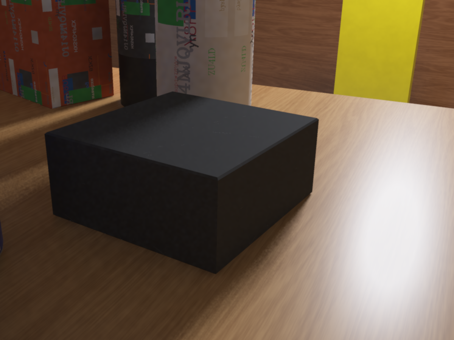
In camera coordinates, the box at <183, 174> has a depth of 0.202 m.
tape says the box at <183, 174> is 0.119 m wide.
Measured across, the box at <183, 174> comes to 0.119 m.
